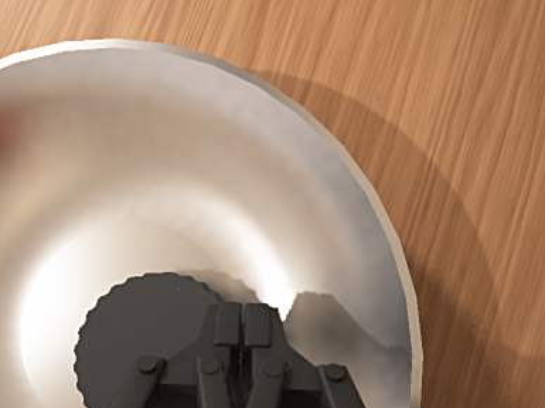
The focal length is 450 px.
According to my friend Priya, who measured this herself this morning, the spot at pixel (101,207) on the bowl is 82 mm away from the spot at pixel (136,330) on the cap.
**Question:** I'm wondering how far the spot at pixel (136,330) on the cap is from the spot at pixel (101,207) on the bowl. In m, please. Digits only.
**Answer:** 0.082

